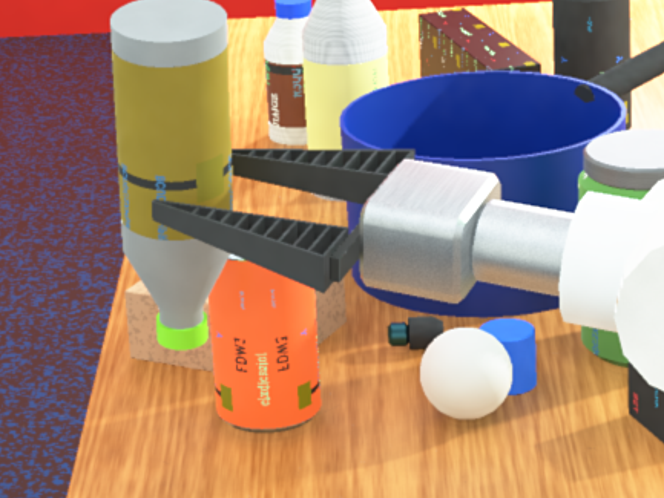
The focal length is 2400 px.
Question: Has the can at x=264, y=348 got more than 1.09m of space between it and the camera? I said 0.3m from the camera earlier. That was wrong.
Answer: yes

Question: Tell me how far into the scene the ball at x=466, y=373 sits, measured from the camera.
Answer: Roughly 1.48m.

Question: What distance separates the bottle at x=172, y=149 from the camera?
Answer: It's roughly 1.32m from the lens.

